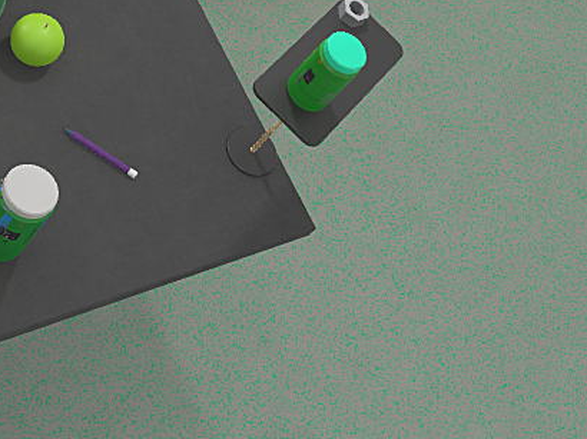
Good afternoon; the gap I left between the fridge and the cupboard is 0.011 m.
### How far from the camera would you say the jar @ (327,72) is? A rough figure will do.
The camera is separated from the jar @ (327,72) by 2 m.

